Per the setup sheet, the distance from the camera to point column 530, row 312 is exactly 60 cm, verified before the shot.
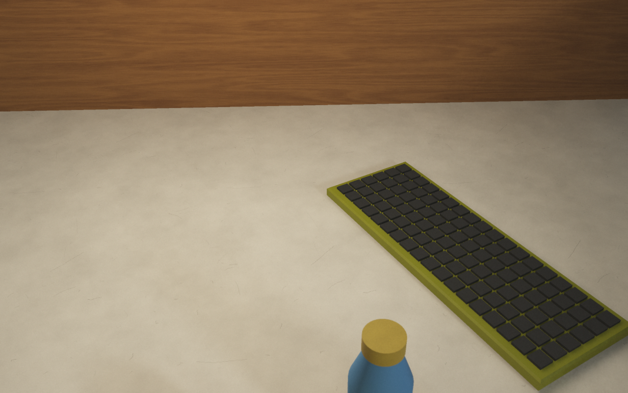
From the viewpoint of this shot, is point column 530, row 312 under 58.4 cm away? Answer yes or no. No
